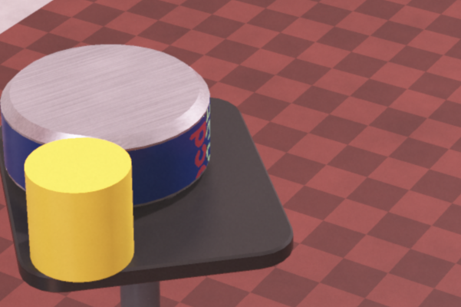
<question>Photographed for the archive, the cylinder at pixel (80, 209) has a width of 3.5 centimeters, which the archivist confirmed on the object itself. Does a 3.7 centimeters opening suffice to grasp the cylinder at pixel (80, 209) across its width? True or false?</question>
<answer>true</answer>
